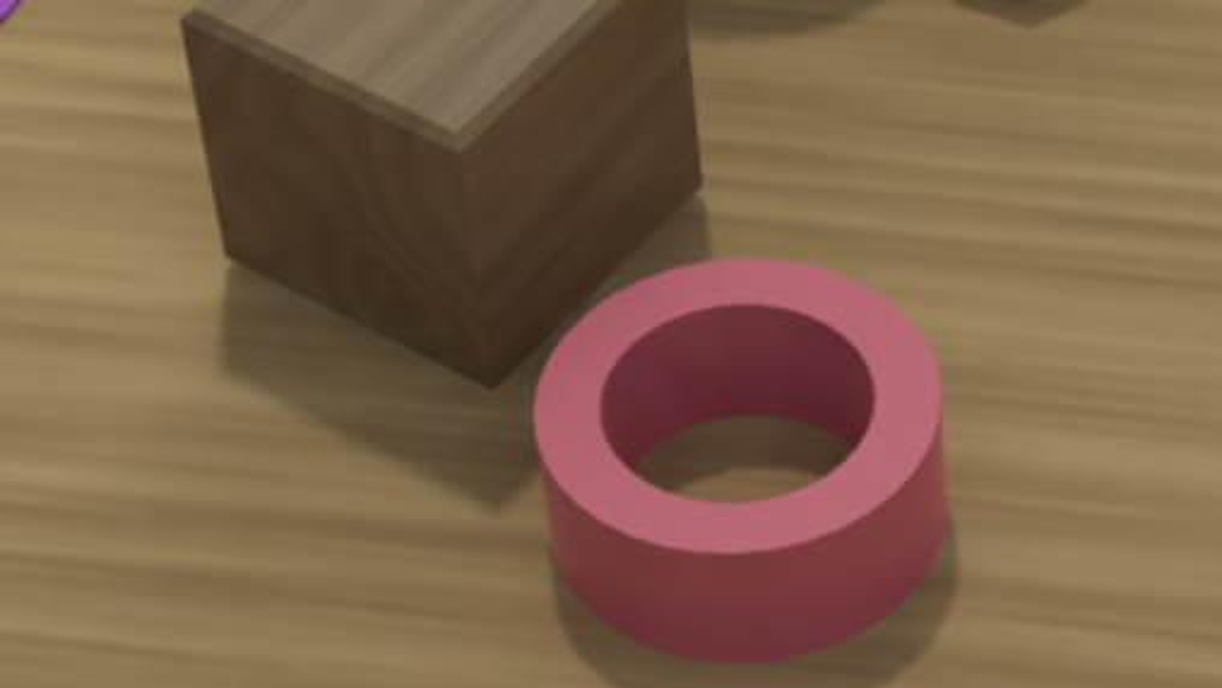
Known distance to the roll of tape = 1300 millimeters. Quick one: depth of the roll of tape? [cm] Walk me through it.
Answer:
Distance from the camera = 130.0 cm (given)
No estimate is needed, so the answer is 130.0 cm.
